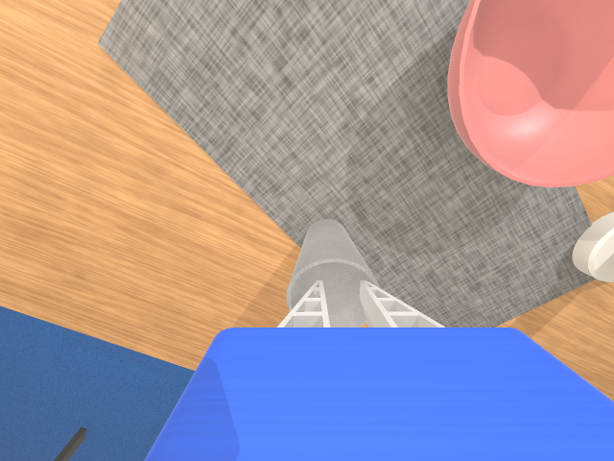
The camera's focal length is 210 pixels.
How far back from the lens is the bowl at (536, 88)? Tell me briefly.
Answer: Looks like 0.203 m.
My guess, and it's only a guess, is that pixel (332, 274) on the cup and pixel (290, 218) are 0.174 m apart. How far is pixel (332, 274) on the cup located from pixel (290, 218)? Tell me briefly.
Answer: That's roughly 0.084 m.
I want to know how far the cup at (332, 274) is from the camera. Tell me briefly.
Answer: It's about 0.246 m away.
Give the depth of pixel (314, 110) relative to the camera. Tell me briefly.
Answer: Its depth is about 0.22 m.
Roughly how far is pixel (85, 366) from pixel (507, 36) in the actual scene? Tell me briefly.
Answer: That's roughly 2.616 m.
